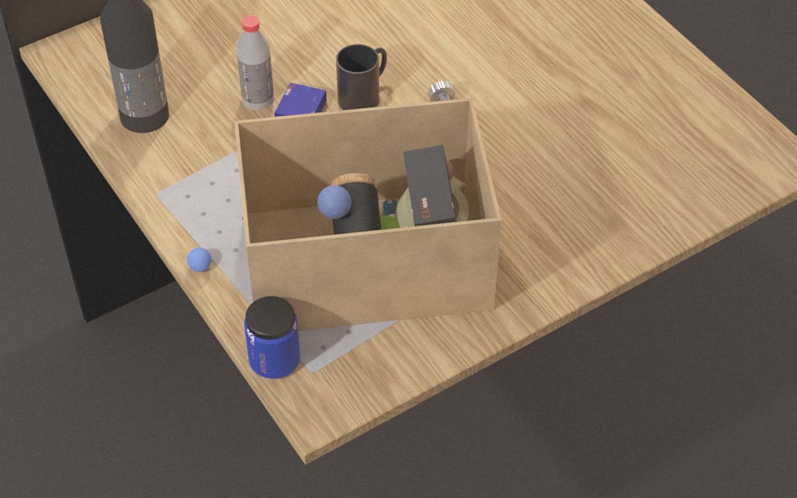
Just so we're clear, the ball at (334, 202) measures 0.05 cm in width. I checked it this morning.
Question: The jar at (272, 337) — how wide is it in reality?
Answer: 0.08 m

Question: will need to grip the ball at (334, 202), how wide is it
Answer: 0.05 cm can't be right. It looks like about 0.05 m.

